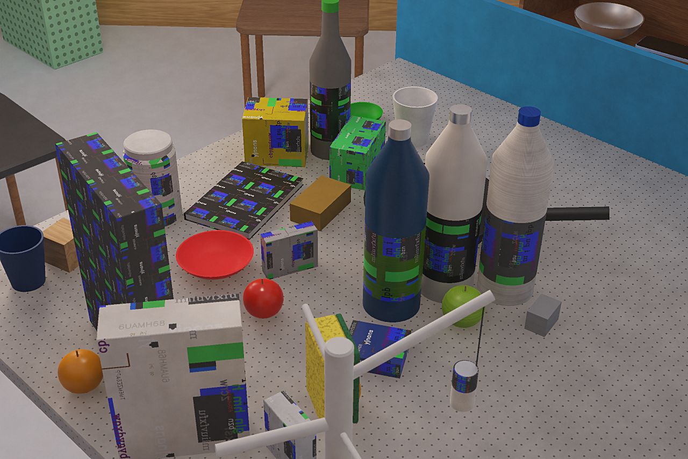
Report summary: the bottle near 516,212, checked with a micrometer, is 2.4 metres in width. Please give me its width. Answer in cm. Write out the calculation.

2.4 metres can't be right, so I'll go by the picture.
Depth ≈ 135.0 cm
Opposite edges: (486, 201), (546, 210)
Span in the image = √((546 − 486)² + (210 − 201)²) = 61 px
Focal length ≈ 940 px
Physical span = depth × span in the image ÷ focal length = 135.0 × 61 ÷ 940 = 8.8 cm
